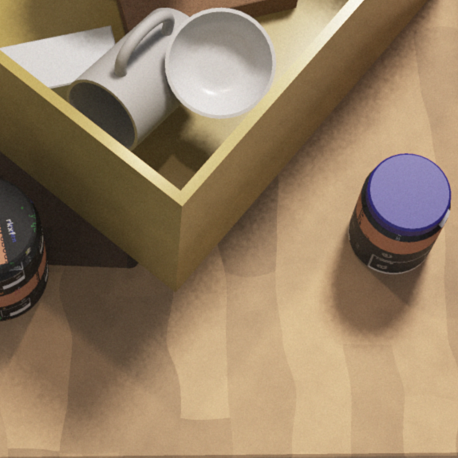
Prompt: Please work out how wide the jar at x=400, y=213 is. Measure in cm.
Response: 7 cm.

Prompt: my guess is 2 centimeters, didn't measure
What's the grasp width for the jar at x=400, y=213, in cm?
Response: 7 cm.

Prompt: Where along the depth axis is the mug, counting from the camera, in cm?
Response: 132 cm.

